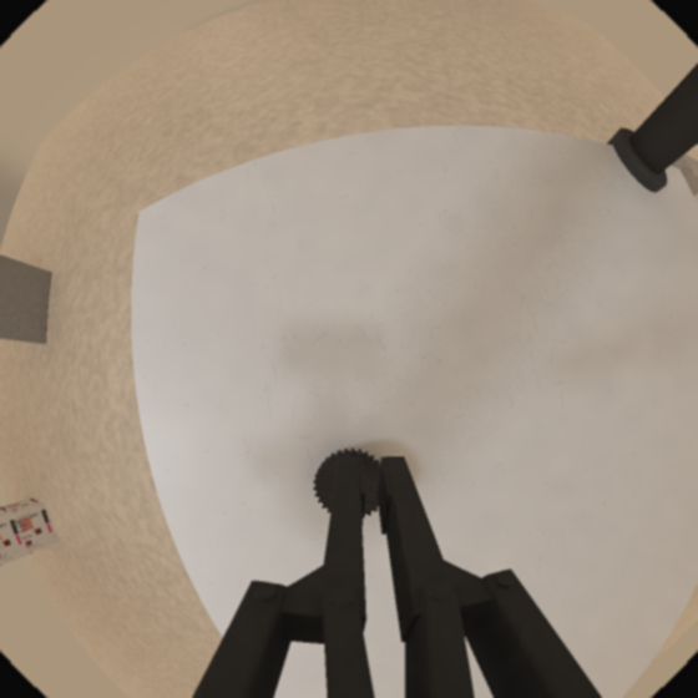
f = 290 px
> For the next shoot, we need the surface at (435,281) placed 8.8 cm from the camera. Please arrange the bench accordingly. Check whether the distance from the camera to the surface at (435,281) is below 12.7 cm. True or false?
false
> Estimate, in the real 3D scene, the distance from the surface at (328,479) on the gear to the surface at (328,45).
roughly 241.3 cm
